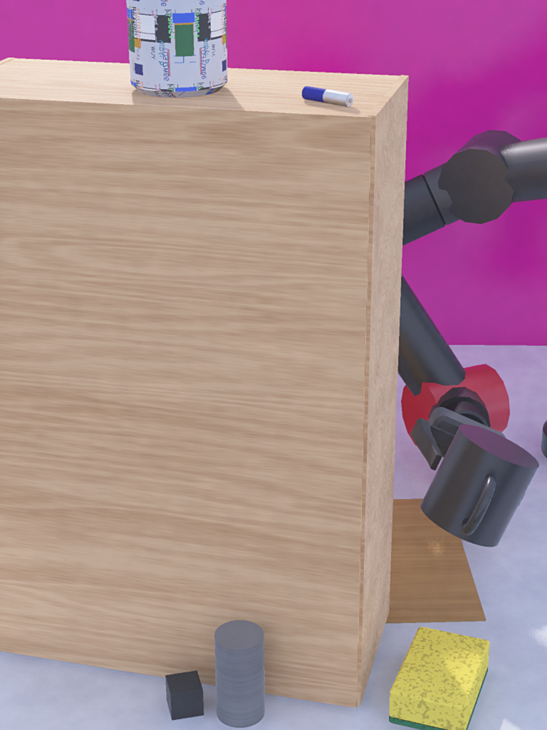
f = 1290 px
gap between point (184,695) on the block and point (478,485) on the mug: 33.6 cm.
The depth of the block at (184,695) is 115.5 cm.
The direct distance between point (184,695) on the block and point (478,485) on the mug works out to 33.6 cm.
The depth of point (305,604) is 114.3 cm.
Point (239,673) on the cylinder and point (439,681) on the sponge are 18 cm apart.
